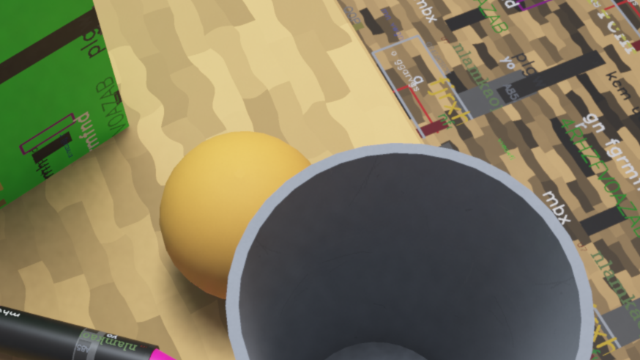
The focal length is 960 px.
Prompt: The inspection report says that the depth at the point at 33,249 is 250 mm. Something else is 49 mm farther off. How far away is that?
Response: 299 mm

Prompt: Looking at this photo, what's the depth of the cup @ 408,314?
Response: 223 mm

